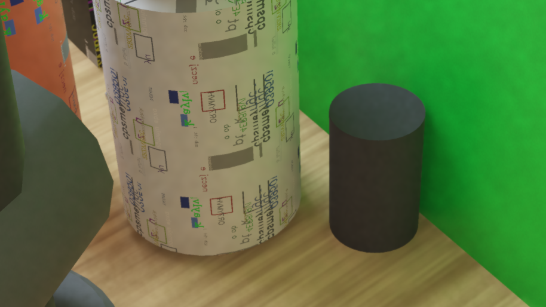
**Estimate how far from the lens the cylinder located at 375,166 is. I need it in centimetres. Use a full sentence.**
The cylinder located at 375,166 is at a depth of 48.3 centimeters.

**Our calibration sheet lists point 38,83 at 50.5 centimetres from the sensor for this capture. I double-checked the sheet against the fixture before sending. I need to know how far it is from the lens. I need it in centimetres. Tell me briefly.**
The camera is separated from point 38,83 by 50.5 centimeters.

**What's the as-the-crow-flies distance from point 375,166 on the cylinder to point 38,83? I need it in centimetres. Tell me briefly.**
Point 375,166 on the cylinder and point 38,83 are 15 centimeters apart.

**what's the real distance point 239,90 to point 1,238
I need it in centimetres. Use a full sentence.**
In the real scene, point 239,90 and point 1,238 are separated by 13 centimeters, point to point.

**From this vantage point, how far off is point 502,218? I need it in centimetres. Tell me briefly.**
The depth of point 502,218 is 47.9 centimeters.

